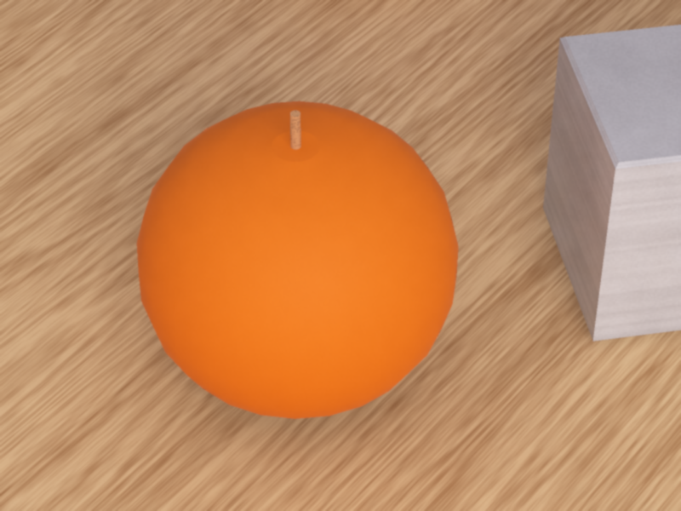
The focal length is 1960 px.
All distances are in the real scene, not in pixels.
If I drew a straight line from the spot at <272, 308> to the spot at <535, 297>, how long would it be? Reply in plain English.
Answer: Somewhere around 10.9 centimetres.
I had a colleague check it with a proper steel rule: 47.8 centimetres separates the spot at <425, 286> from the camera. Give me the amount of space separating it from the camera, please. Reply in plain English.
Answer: It's 47.8 centimetres, as stated.
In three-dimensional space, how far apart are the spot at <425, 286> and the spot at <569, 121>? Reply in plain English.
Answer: I get 8 centimetres.
